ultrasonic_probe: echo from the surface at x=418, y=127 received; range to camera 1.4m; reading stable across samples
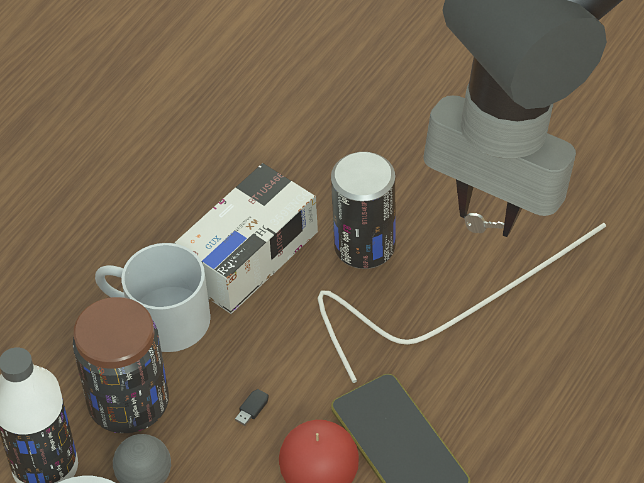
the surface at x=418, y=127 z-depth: 1.4m
